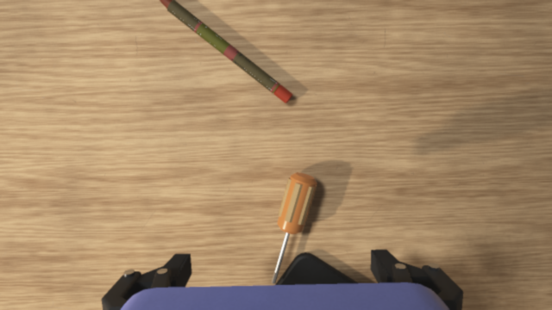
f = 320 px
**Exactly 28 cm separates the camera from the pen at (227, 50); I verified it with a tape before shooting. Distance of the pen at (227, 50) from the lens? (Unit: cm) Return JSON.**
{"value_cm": 28}

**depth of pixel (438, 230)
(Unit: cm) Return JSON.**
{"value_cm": 32}

